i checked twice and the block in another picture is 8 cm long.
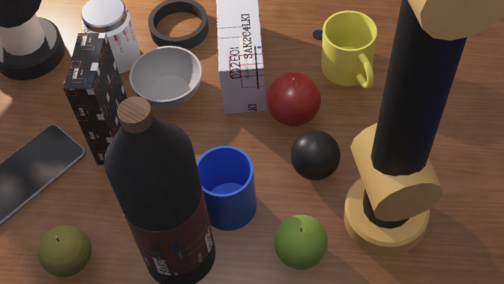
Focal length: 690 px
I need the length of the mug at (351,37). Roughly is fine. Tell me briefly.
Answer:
The longest visible dimension of the mug at (351,37) is 11 cm.
